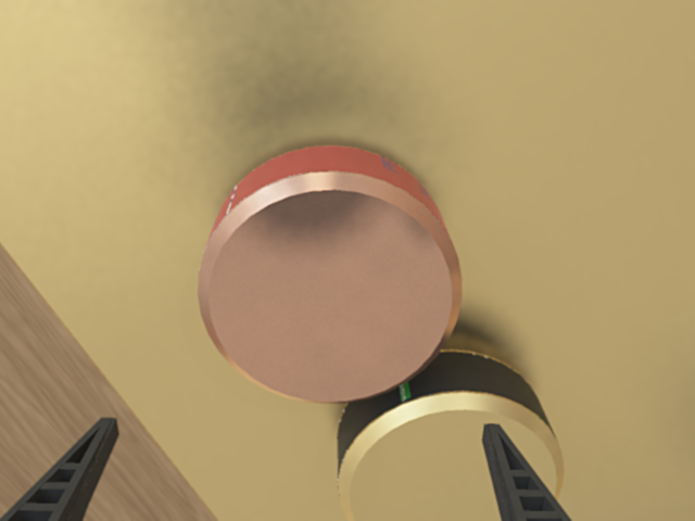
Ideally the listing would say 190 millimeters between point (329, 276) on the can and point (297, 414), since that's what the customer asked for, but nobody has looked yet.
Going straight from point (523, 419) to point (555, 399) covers 45 millimeters.
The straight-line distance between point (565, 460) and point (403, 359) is 115 millimeters.
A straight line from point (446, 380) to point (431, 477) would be 37 millimeters long.
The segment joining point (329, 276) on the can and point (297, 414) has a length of 90 millimeters.
